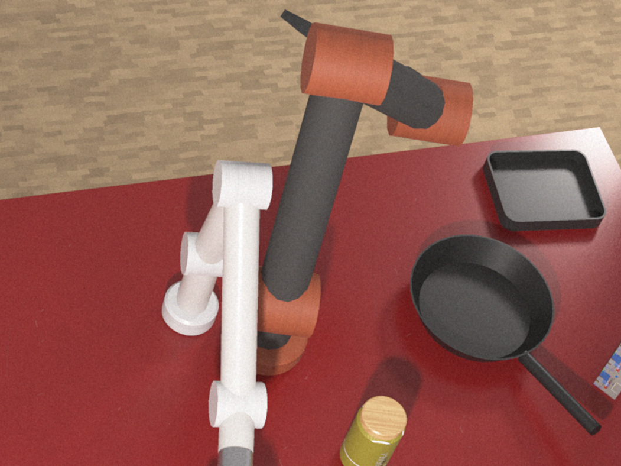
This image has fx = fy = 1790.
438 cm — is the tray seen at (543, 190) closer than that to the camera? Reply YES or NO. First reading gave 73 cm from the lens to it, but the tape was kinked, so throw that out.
YES.
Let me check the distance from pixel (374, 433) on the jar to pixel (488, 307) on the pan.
Straight-line distance, pixel (374, 433) on the jar to pixel (488, 307) on the pan: 42 cm.
